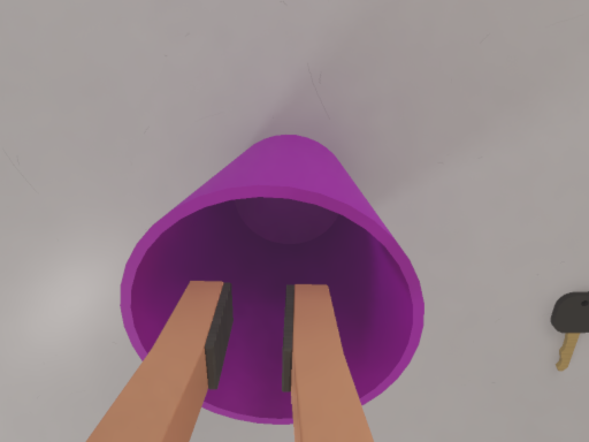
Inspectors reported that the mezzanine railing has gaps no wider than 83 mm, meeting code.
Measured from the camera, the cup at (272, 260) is 190 mm away.
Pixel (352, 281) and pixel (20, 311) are 205 mm apart.
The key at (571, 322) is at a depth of 219 mm.
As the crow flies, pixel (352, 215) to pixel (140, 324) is 70 mm.
